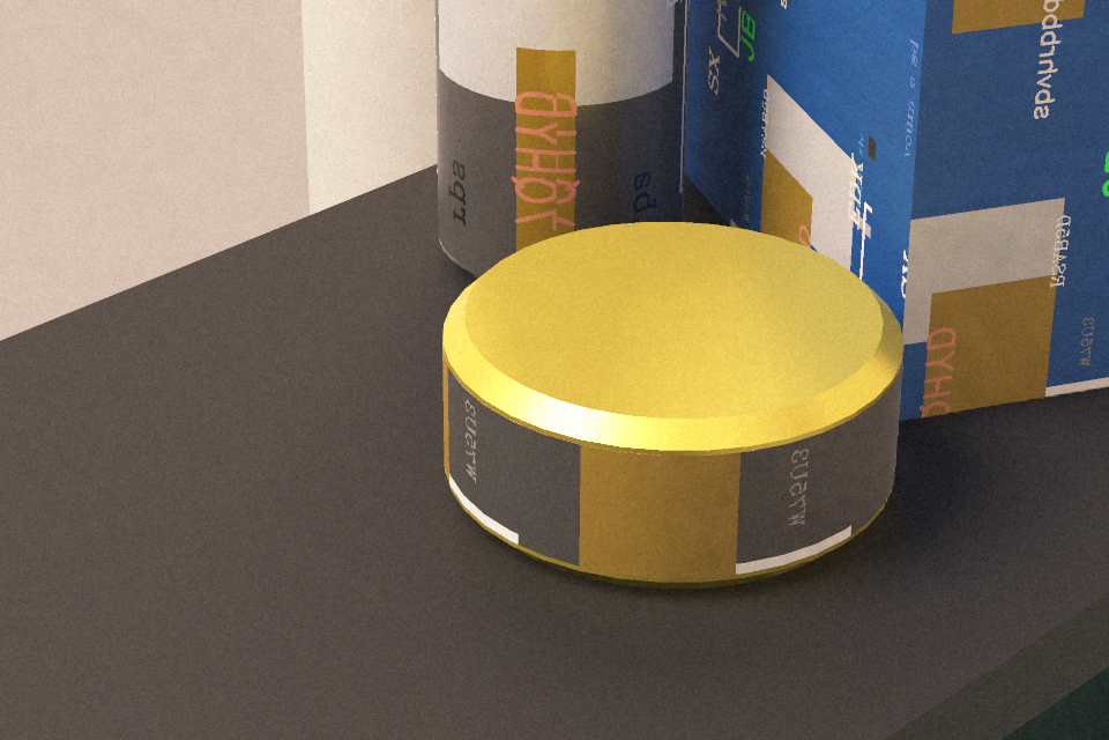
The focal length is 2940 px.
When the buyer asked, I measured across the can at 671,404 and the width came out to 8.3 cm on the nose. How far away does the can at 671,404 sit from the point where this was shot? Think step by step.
Actual size ≈ 8.3 cm (as stated)
Edges: (444, 405), (899, 405)
Size in the image = 899 − 444 = 455 px
Distance from the camera = focal length × actual size / size in the image = 2940 × 8.3 / 455 = 53.6 cm
